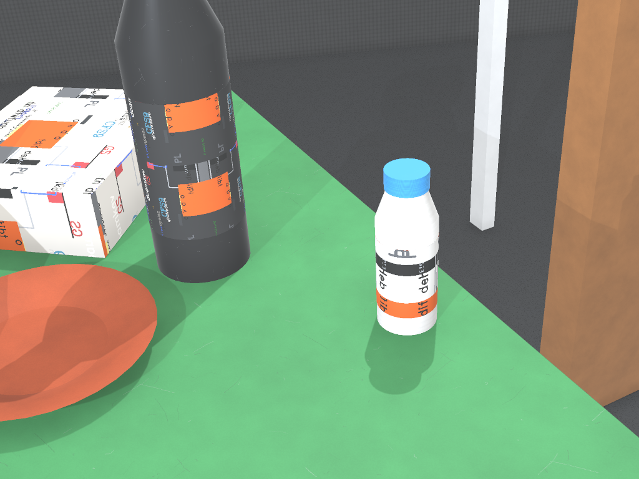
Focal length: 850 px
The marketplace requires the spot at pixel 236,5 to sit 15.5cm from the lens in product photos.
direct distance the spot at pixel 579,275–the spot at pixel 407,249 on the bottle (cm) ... 105.6
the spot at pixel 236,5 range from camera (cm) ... 342.4
